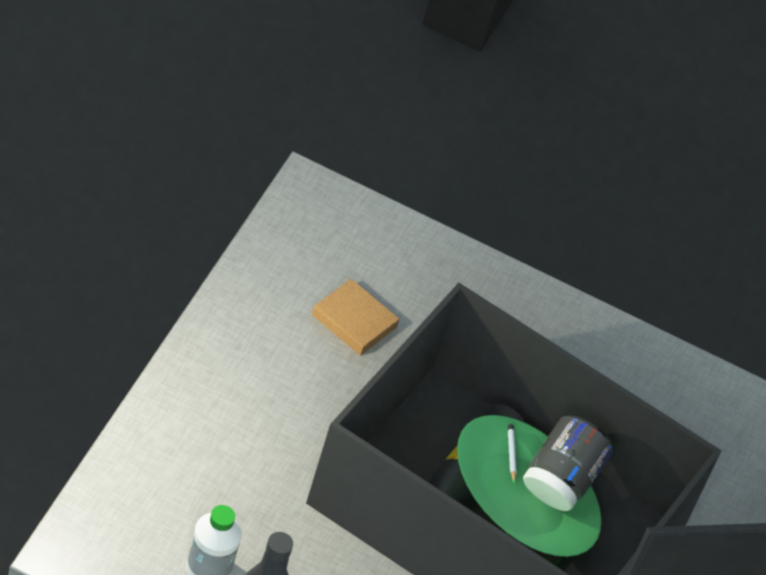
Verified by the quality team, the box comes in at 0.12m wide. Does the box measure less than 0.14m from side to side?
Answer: yes
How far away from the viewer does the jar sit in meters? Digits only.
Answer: 4.99
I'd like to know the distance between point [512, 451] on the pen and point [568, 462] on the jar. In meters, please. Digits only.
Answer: 0.12
